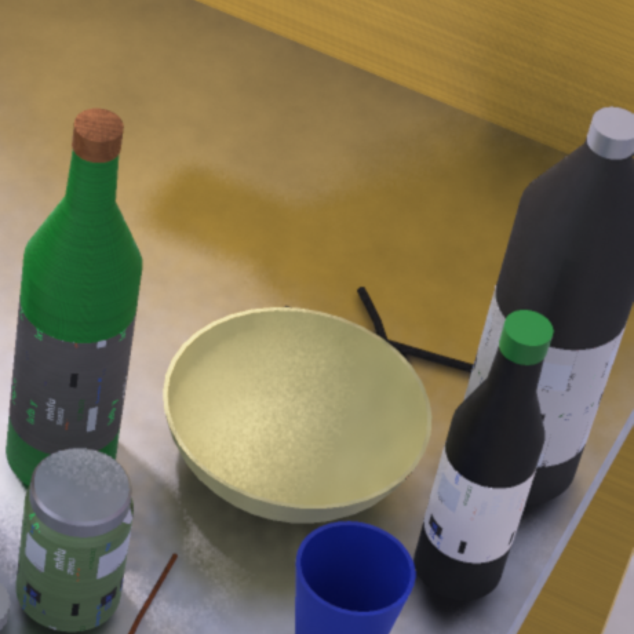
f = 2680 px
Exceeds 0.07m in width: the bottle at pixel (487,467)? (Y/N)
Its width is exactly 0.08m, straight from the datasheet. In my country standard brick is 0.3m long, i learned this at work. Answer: Y
